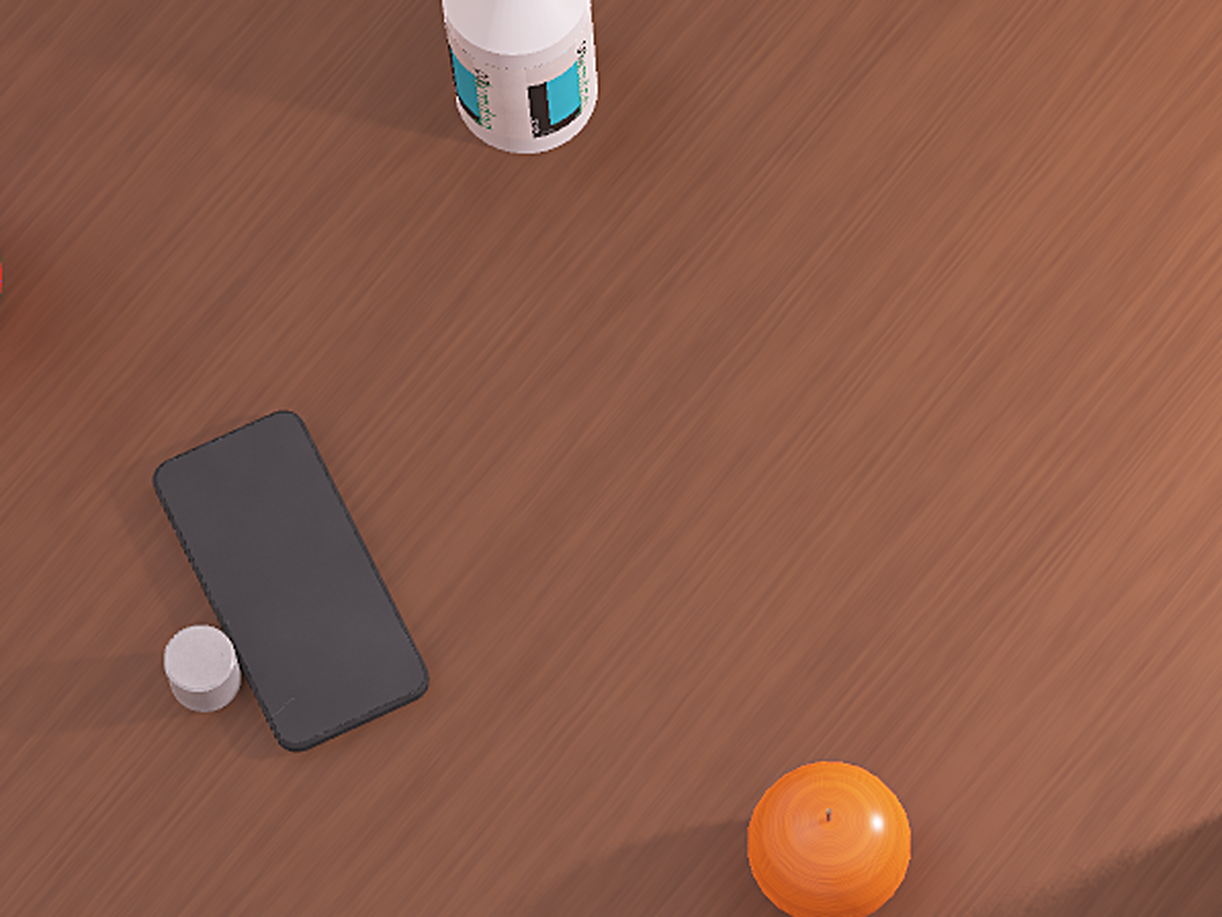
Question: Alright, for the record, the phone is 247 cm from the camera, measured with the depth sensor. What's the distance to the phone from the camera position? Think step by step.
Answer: Distance from the camera ≈ 247.0 cm (from the question)
Answer: 247.0 cm
